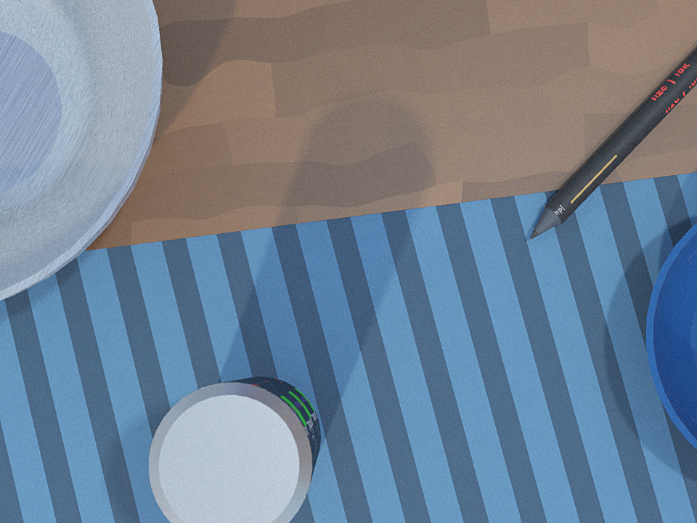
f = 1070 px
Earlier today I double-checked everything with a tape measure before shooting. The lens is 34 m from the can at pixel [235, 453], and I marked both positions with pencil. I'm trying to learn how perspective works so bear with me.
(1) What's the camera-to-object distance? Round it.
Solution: Roughly 34 cm. The 34 m figure must have the wrong number or unit.
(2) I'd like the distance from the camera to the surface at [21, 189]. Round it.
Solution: ~48 cm
